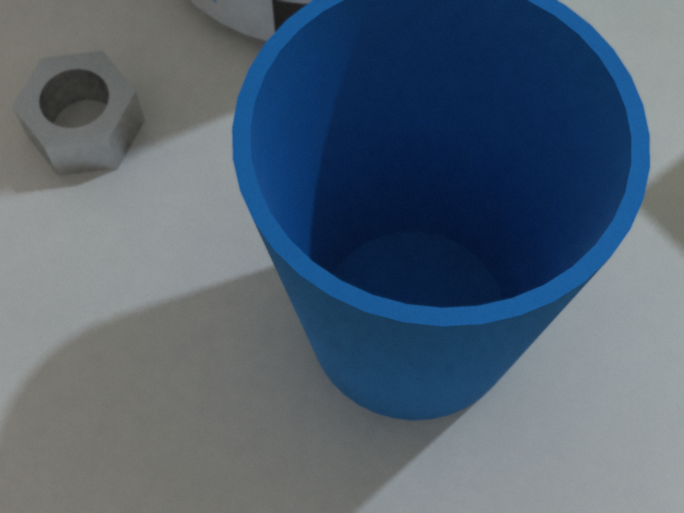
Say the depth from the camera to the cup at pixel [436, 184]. Around 244 millimeters.
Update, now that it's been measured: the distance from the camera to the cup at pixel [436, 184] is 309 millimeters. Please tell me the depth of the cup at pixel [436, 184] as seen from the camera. 309 millimeters.
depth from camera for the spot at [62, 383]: Around 315 millimeters.
